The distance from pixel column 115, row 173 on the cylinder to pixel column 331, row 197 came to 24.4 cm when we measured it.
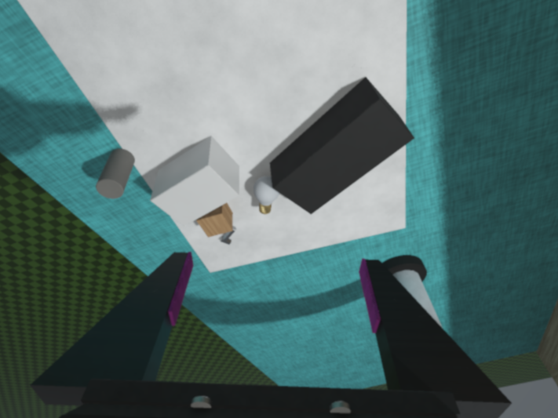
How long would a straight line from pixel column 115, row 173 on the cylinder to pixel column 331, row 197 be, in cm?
24.4 cm.
